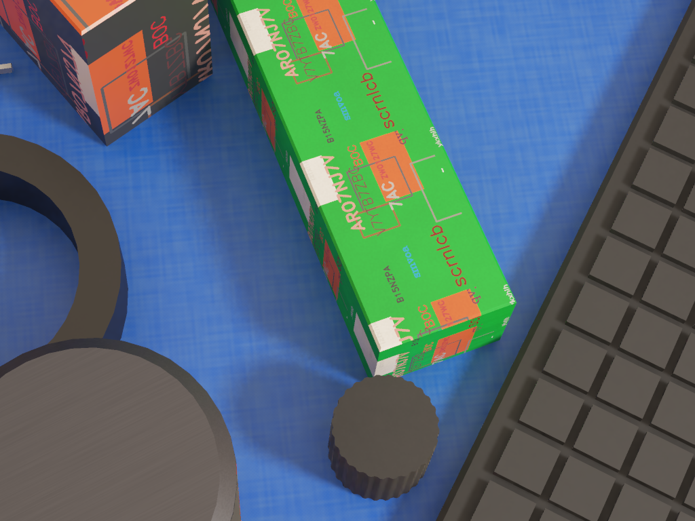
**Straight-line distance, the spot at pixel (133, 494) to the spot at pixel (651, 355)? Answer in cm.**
I'd say 19.4 centimeters.

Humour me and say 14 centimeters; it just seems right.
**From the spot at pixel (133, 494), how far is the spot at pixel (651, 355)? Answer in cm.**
About 19.4 centimeters apart.

